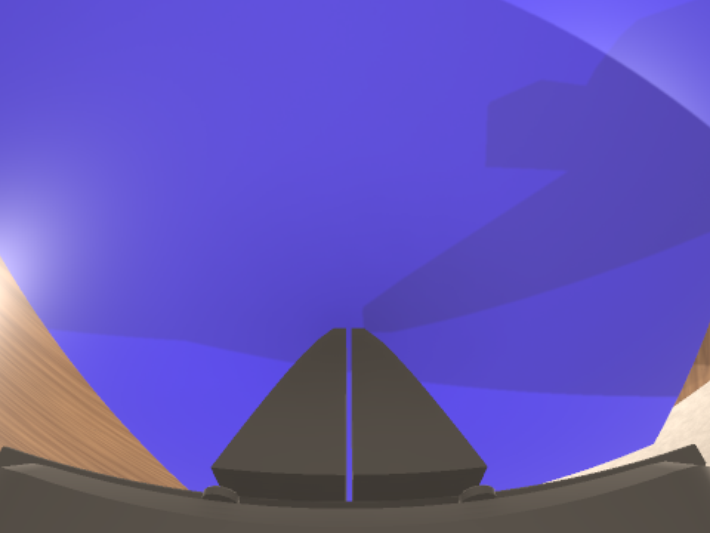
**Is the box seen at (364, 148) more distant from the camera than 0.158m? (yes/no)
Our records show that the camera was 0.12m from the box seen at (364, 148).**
no

